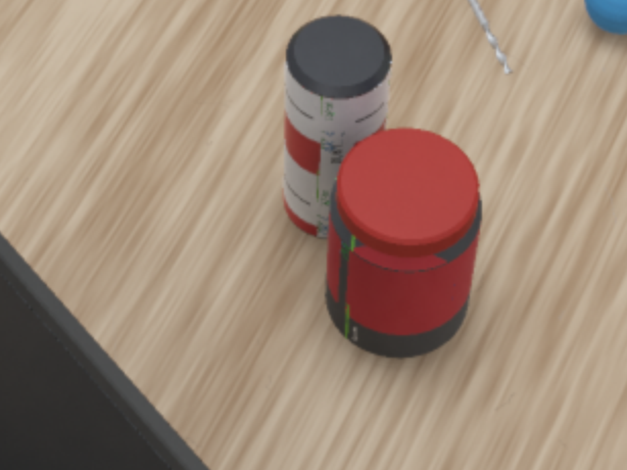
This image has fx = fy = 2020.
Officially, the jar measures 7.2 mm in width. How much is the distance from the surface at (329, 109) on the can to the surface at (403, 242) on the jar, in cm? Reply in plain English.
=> Straight line: 7.9 cm.
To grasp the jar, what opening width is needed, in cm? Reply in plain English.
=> About 7.2 cm, going by the photo. Is 7.2 mm a typo?
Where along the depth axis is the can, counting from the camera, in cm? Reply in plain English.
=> Around 100.1 cm.
